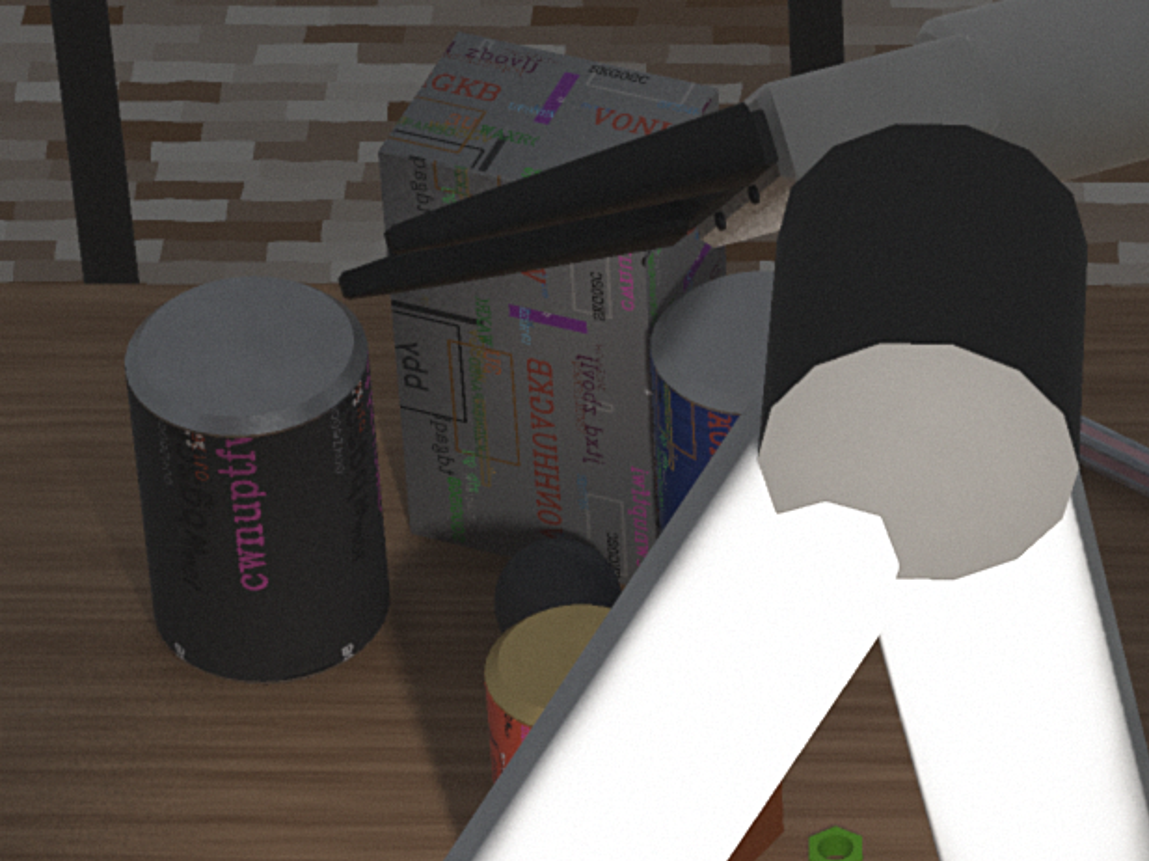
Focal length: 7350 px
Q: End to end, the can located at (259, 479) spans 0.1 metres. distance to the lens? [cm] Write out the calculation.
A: Physical size = 10.0 cm (from the question)
Edge pixels: (239, 279), (276, 683)
Size in pixels = √((276 − 239)² + (683 − 279)²) = 406 px
Distance from the camera = focal length × physical size / size in pixels = 7350 × 10.0 / 406 = 181.0 cm
